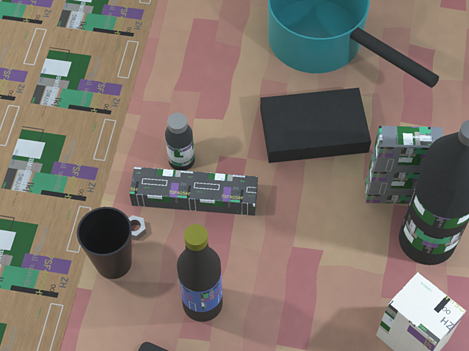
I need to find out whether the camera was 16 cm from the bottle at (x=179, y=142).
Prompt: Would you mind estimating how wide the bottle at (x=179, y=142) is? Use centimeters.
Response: 4.1 centimeters

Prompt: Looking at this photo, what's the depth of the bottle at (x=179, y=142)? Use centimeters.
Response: 137.6 centimeters

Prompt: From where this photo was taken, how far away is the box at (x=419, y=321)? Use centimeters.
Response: 118.8 centimeters

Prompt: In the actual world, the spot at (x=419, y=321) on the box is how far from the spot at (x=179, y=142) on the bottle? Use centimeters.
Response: 45.4 centimeters

